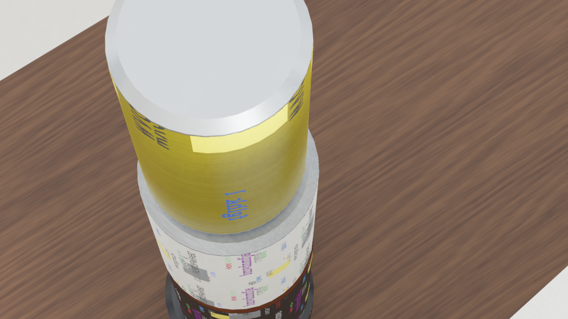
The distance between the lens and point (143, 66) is 39.6 cm.
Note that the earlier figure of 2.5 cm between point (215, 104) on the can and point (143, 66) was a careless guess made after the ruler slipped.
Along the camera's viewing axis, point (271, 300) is 60.3 cm out.
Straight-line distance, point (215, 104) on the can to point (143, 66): 2.6 cm.
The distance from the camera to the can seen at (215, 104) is 39.2 cm.
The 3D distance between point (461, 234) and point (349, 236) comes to 6.8 cm.
